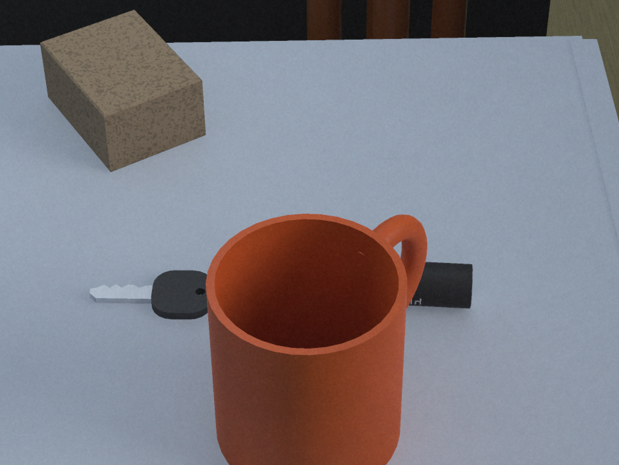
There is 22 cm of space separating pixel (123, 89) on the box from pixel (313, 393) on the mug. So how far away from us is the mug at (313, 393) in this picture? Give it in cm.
54cm.
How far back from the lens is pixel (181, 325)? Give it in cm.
64.3cm.
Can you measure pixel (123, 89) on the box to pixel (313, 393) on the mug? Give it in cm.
22cm.
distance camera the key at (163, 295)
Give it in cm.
65.1cm.
